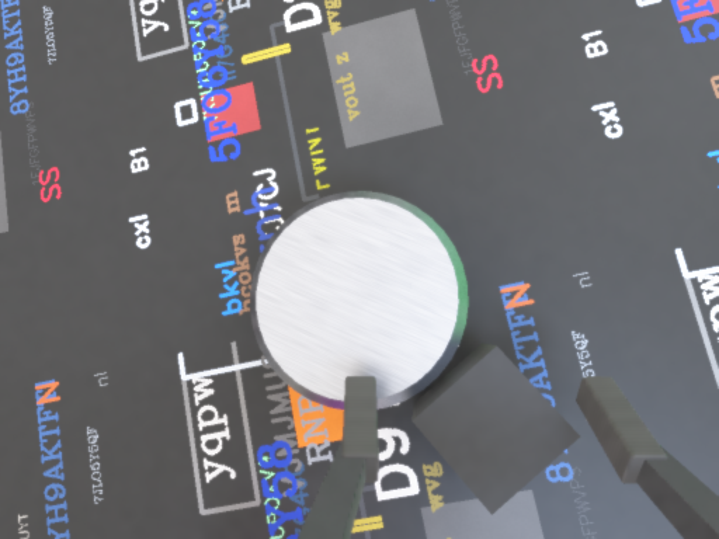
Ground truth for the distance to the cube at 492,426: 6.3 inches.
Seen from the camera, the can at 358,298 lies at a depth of 6.9 inches.
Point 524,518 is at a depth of 7.5 inches.
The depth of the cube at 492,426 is 6.3 inches.
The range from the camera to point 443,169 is 8.5 inches.
